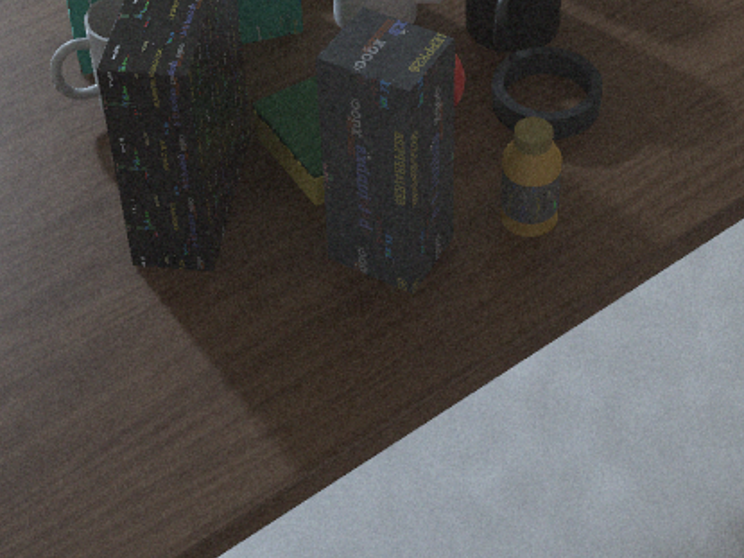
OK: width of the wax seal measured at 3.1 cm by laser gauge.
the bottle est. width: 4 cm.
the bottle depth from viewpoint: 126 cm.
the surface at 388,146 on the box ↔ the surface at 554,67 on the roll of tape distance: 32 cm.
